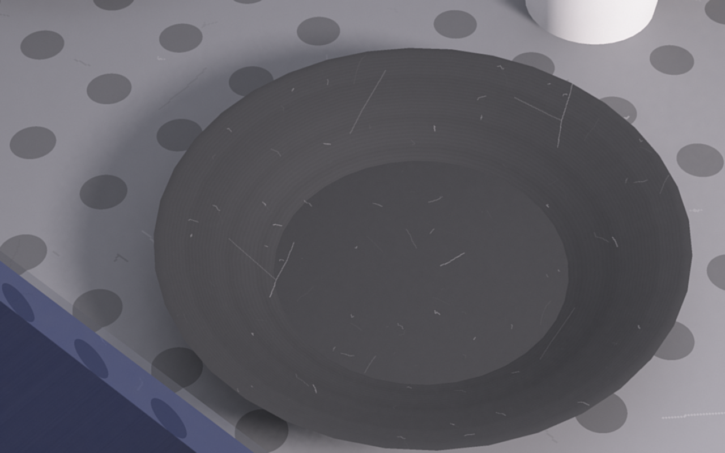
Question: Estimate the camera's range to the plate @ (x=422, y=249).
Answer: Its depth is about 534 millimeters.

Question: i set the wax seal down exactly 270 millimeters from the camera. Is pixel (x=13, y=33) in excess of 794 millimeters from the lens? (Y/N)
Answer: N

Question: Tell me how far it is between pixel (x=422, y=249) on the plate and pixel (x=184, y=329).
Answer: About 88 millimeters, straight-line.

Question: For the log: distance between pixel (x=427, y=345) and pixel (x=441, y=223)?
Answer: Just about 51 millimeters.

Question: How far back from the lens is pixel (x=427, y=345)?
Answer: Depth: 508 millimeters.

